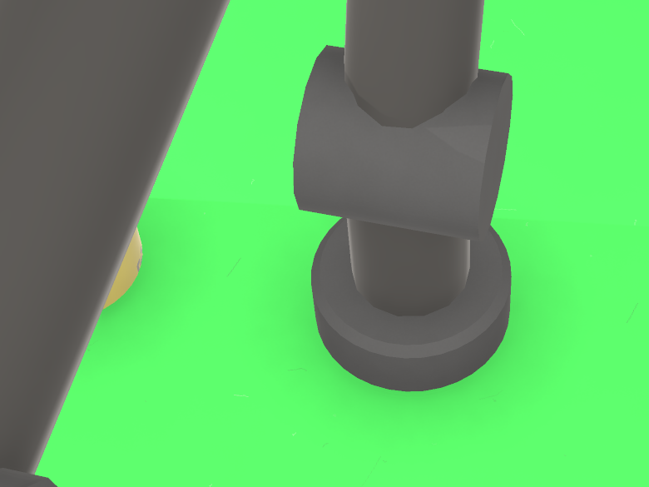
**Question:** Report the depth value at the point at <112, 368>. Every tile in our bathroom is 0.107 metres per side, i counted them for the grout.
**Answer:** 0.702 metres.

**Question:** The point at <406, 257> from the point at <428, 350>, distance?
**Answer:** 0.048 metres.

